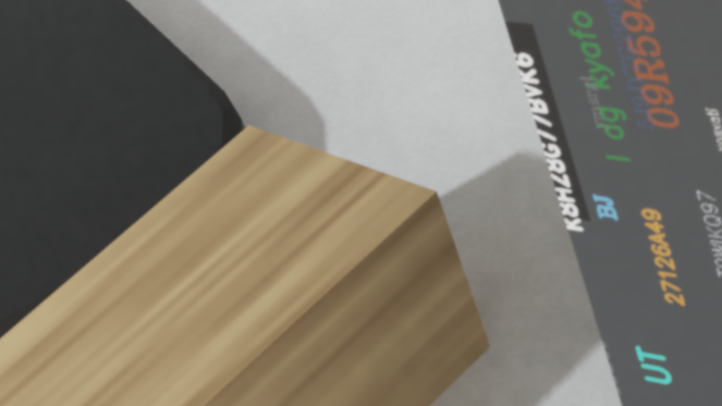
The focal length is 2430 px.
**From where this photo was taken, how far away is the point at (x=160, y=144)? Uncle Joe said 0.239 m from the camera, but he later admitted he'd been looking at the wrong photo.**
~0.324 m

